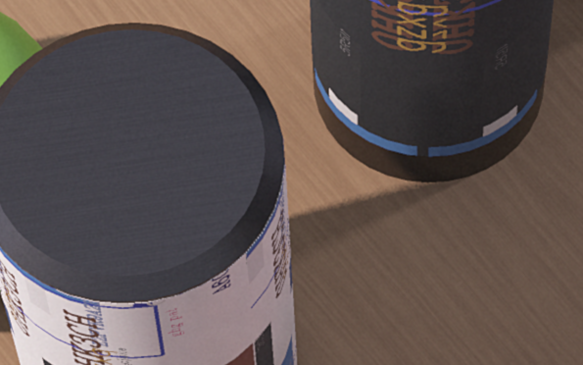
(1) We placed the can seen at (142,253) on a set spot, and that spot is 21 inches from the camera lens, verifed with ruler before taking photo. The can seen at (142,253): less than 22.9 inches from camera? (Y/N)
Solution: Y.
